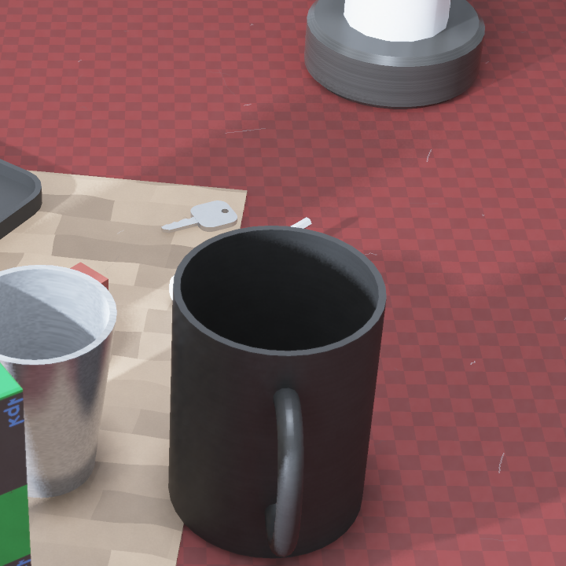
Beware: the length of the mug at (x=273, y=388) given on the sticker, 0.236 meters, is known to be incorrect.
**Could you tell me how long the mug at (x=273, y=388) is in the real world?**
0.139 meters

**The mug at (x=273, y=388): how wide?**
0.082 meters

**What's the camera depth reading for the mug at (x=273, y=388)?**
0.654 meters

